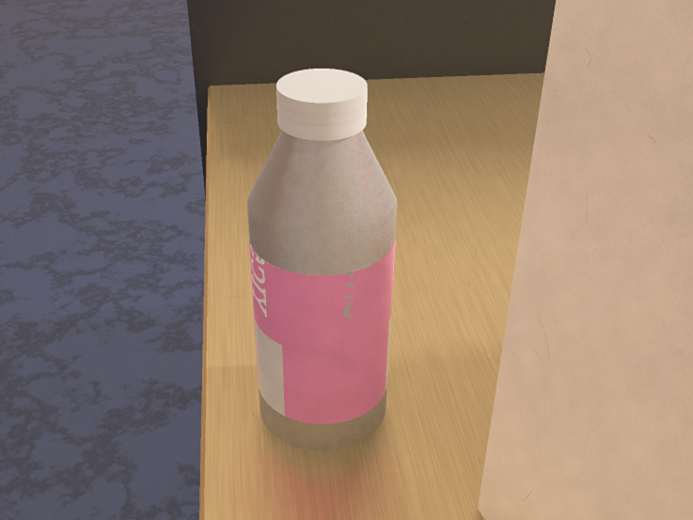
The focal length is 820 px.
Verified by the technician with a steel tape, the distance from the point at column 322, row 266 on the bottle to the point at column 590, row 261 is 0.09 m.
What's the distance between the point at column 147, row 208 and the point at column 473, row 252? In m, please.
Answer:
1.28 m
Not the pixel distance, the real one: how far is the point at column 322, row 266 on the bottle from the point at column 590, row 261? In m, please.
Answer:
0.09 m
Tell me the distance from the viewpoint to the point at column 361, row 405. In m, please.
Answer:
0.29 m
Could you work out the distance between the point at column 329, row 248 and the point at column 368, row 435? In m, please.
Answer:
0.09 m
